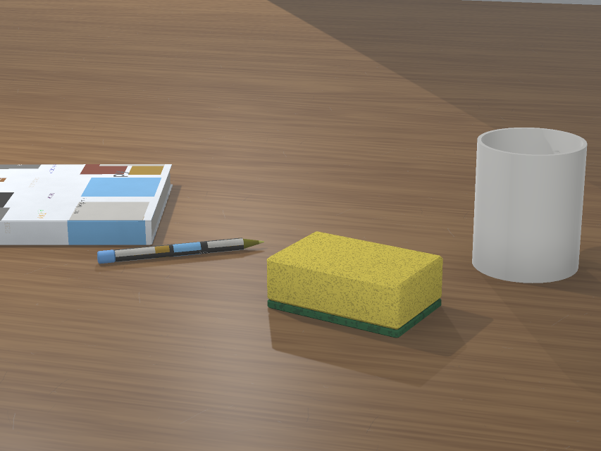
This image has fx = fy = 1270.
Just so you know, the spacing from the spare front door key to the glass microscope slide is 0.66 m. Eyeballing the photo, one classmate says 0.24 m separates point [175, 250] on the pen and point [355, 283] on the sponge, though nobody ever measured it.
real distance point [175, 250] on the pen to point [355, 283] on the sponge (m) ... 0.206
